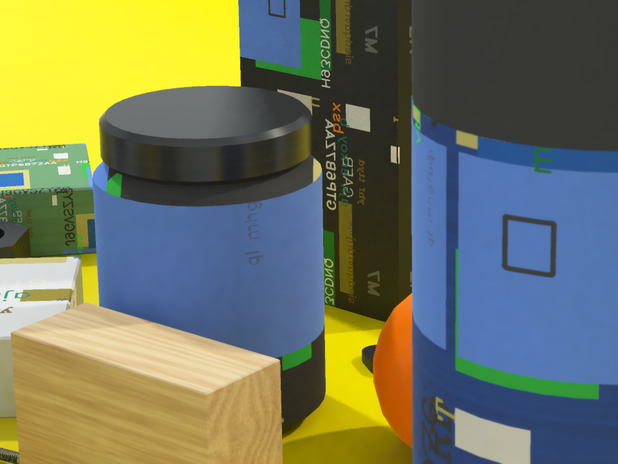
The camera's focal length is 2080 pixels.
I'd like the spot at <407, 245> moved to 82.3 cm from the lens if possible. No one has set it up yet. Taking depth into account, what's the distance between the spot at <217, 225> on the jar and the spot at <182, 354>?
4.5 cm.
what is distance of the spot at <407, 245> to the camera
75.7 cm.
